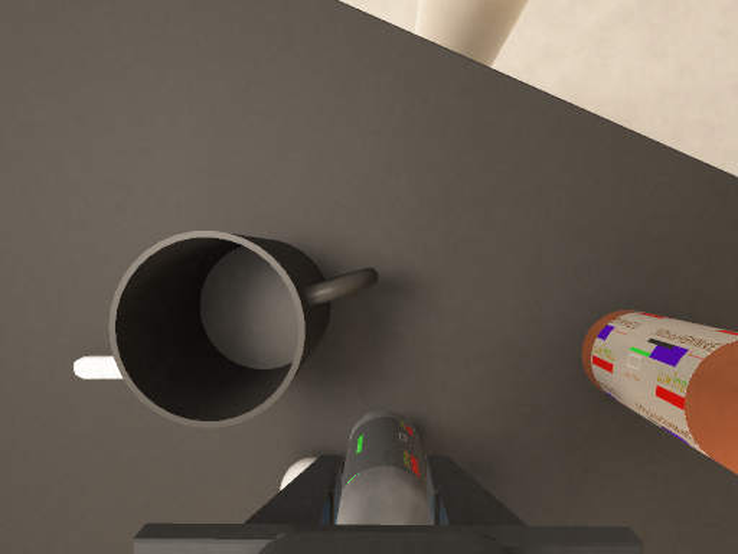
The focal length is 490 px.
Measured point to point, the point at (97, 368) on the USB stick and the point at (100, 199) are 115 mm apart.
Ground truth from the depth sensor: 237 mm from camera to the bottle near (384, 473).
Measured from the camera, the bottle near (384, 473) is 237 mm away.
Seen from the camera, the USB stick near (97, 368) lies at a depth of 332 mm.
